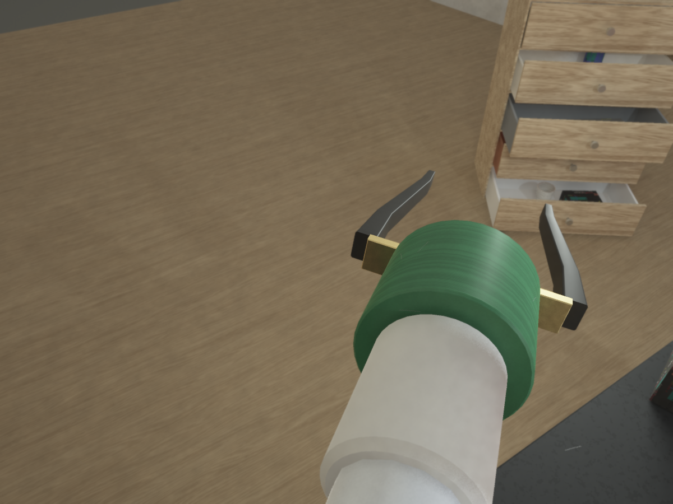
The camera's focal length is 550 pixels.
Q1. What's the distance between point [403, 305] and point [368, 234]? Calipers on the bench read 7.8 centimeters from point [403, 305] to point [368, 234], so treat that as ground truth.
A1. 7.8 centimeters.

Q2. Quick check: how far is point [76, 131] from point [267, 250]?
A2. 133.7 centimeters.

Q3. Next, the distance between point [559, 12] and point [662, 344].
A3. 113.5 centimeters.

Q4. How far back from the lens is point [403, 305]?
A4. 22.6 centimeters.

